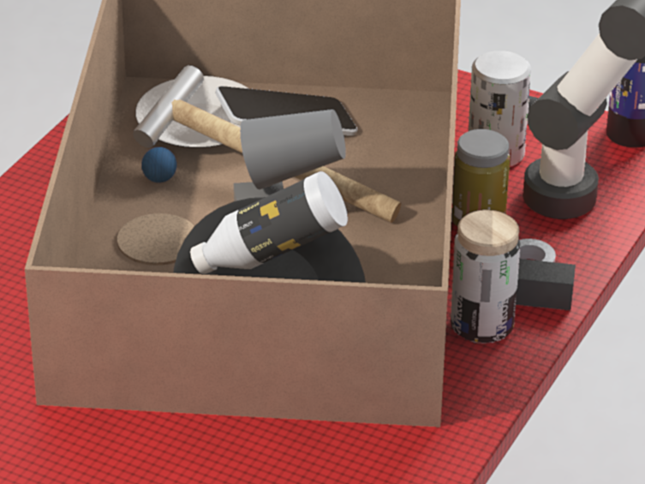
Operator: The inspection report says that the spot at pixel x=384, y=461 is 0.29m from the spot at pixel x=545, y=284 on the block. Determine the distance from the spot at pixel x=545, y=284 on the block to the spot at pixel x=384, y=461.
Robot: 0.29m
